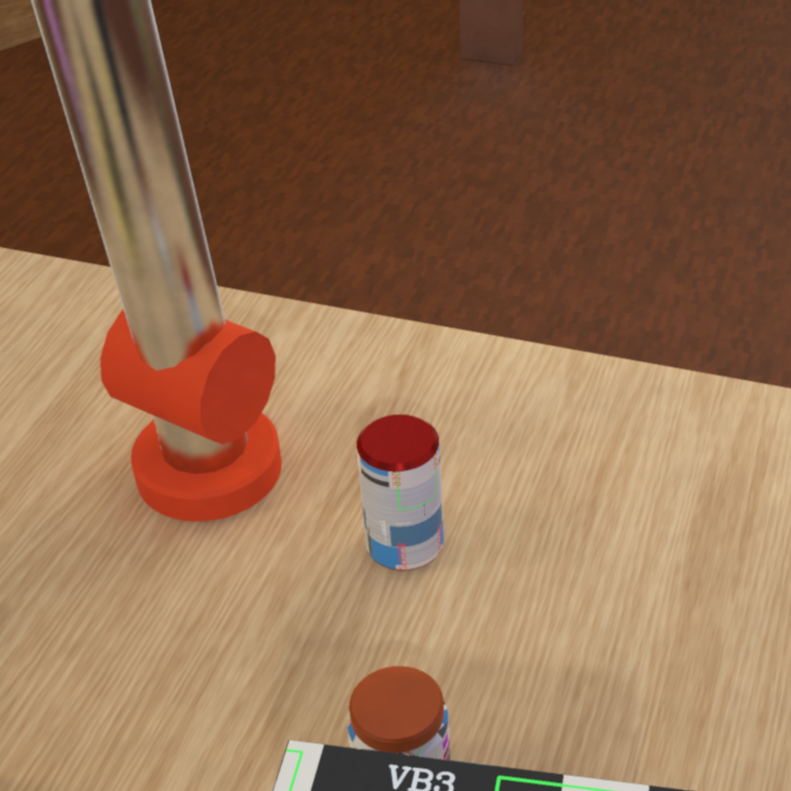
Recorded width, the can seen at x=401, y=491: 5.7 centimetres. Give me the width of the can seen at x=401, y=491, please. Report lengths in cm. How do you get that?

Actual size = 5.7 cm (as stated)
There's nothing to calculate: the width is 5.7 cm.
